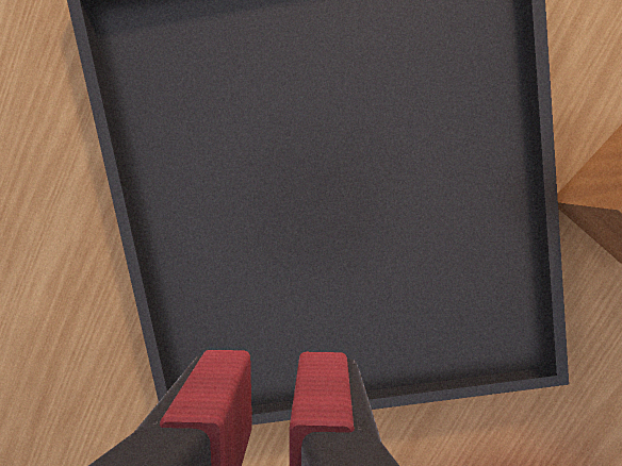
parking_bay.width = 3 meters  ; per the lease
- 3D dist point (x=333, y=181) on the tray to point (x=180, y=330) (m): 0.129
